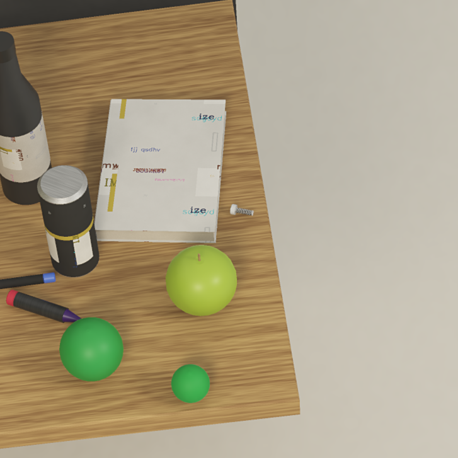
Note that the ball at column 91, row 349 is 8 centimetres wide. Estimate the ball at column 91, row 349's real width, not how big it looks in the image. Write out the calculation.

Physical size ~ 8.0 cm, as given
So the width is 8.0 cm.
